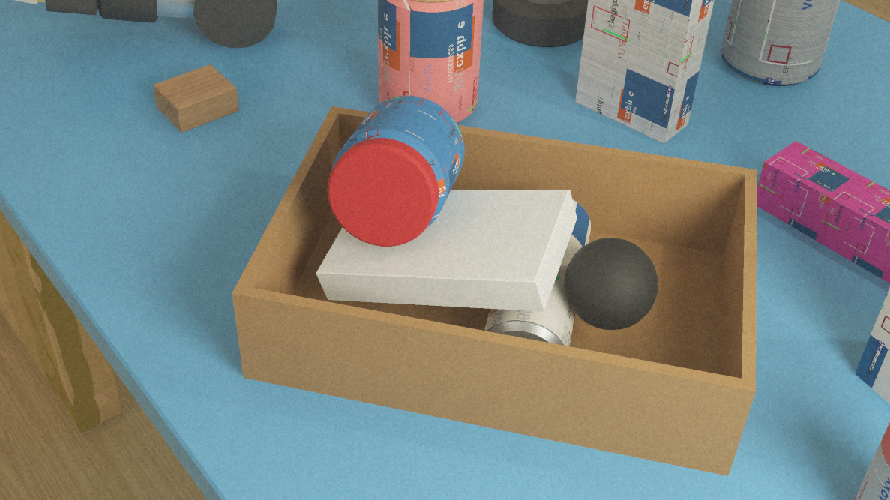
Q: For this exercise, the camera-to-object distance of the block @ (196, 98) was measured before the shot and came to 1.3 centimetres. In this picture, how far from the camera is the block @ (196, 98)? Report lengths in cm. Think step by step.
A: 1.3 centimetres can't be right, so I'll go by the picture.
Actual size ≈ 6.3 cm
Endpoints: (160, 111), (232, 85)
Apparent size = √((232 - 160)² + (111 - 85)²) = 77 px
Focal length ≈ 1080 px
Distance = focal length × actual size / apparent size = 1080 × 6.3 / 77 = 88.4 cm
